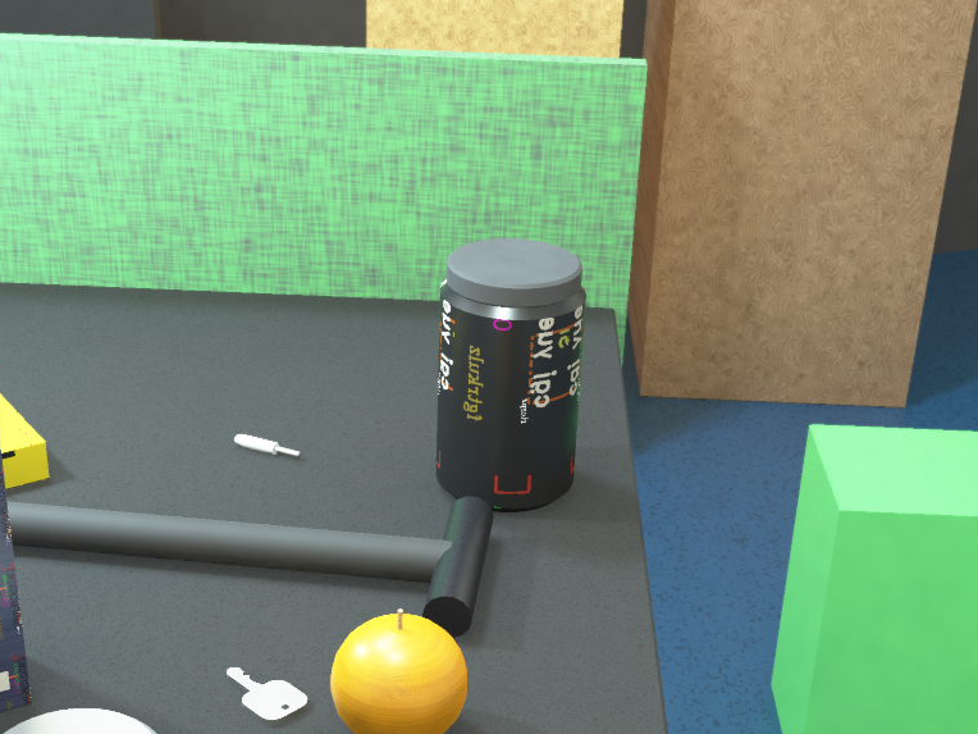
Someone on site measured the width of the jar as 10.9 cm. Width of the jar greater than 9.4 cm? Yes.
